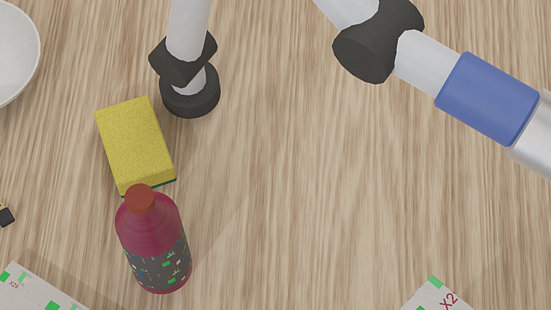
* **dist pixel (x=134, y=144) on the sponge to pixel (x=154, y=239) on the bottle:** 20.1 centimeters
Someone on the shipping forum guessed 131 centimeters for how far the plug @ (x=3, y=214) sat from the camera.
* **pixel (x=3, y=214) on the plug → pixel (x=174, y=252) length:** 25 centimeters
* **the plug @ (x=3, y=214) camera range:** 128.4 centimeters
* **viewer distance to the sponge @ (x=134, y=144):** 128.7 centimeters
